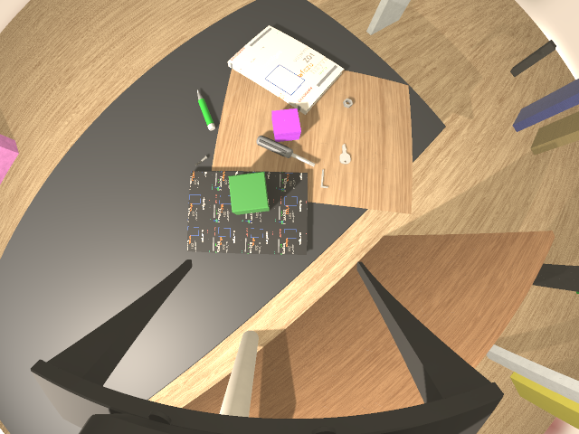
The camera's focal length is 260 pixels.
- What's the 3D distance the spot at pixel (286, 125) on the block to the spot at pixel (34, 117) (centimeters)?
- 233.7 cm
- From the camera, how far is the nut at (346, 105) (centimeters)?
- 46.8 cm
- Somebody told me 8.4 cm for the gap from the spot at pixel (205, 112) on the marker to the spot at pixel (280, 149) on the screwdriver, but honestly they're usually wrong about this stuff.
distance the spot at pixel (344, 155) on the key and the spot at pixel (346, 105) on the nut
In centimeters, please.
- 10.4 cm
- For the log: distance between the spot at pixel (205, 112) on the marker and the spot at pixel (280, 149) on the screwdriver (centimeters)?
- 16 cm
